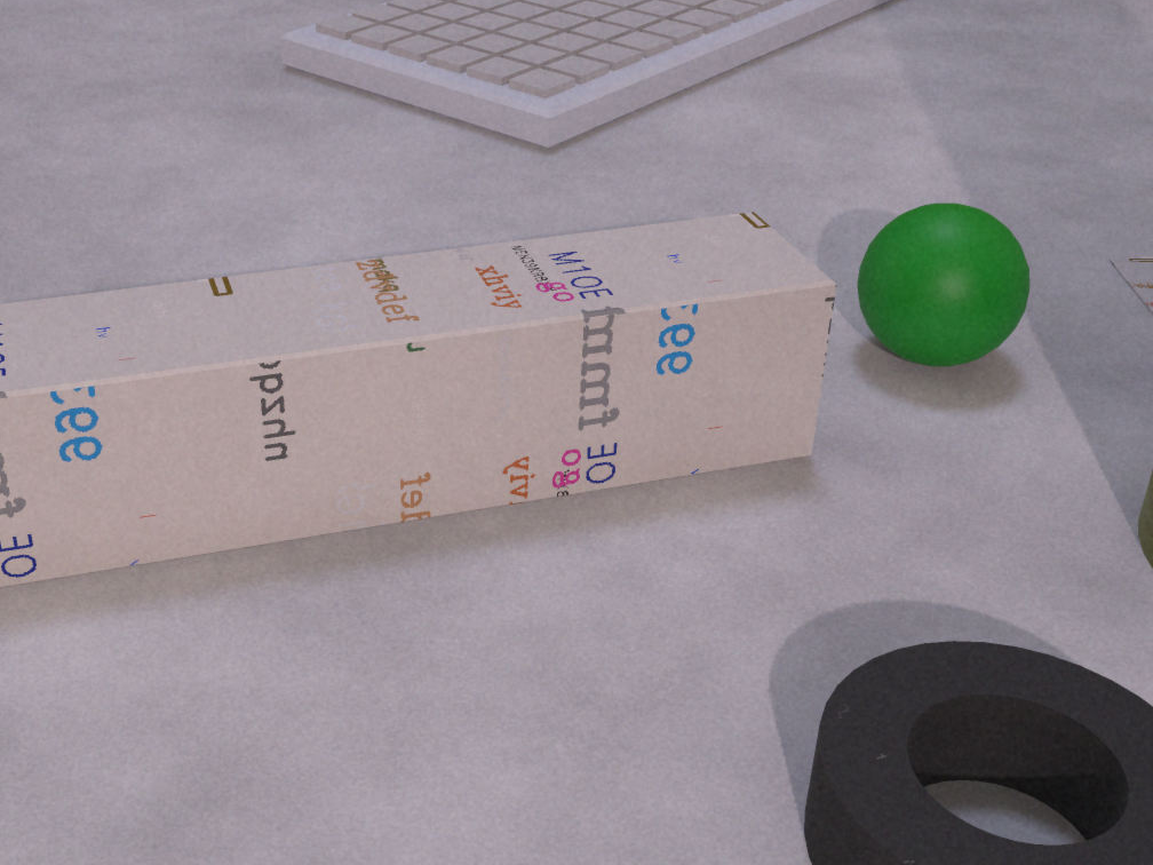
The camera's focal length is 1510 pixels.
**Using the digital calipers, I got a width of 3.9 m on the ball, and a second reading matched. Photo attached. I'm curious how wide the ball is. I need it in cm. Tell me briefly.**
I think there's been a mix-up: it looks like 3.9 centimetres, not 3.9 m.

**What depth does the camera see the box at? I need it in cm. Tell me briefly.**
I'd say 30 centimetres.

